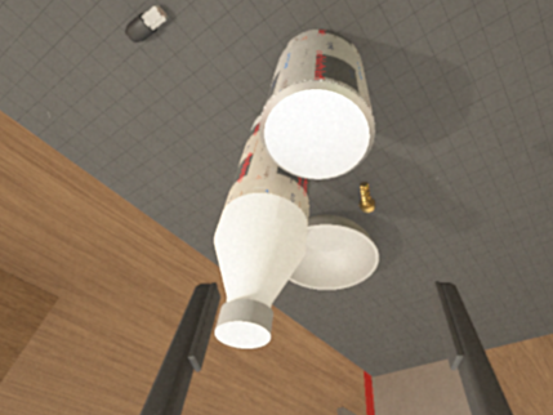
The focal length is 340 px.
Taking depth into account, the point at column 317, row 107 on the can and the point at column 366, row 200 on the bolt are 8 inches apart.
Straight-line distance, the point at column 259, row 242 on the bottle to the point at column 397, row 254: 12 inches.
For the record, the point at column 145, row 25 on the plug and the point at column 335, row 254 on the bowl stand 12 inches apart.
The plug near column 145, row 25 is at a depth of 10 inches.
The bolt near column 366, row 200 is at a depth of 13 inches.
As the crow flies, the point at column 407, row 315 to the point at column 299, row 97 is 18 inches.
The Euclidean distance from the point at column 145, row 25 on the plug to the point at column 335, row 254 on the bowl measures 12 inches.
